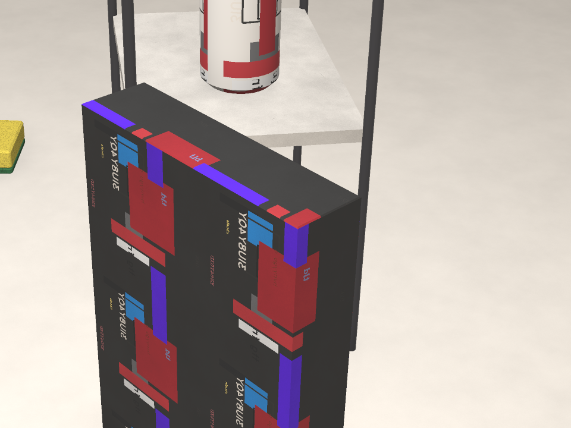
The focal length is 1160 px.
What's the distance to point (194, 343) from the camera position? Approx. 739mm
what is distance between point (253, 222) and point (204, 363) Approx. 133mm
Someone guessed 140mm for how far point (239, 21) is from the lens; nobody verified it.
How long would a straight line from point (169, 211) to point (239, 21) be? Approx. 225mm
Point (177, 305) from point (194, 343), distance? Approx. 27mm
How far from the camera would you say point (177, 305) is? Approx. 738mm
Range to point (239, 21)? Approx. 876mm
